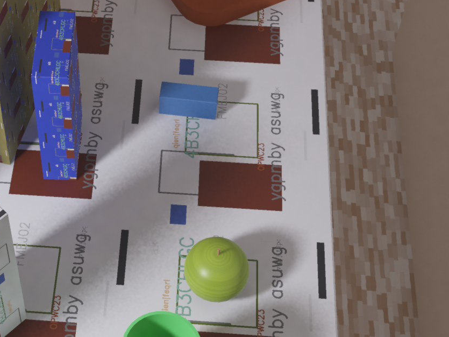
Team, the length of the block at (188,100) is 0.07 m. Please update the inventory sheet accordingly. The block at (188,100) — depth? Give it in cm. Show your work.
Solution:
Physical size = 7.0 cm (from the question)
Opposite edges: (159, 97), (217, 103)
Size in pixels = √((217 - 159)² + (103 - 97)²) = 58 px
Focal length ≈ 1060 px
Depth = focal length × physical size / size in pixels = 1060 × 7.0 / 58 = 127.9 cm
